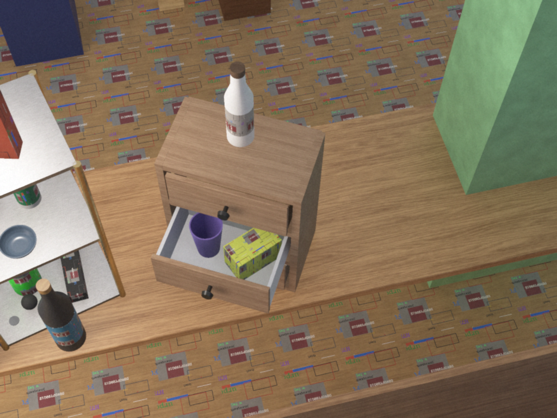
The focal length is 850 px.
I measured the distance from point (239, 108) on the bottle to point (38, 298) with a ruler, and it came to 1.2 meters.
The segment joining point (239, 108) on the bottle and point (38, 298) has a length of 1.2 meters.
